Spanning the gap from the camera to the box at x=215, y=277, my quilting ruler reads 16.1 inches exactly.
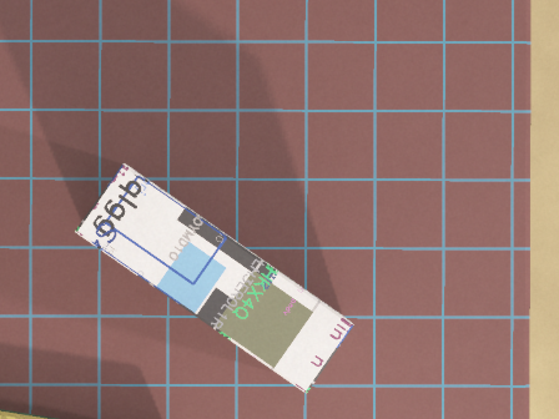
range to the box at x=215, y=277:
16.1 inches
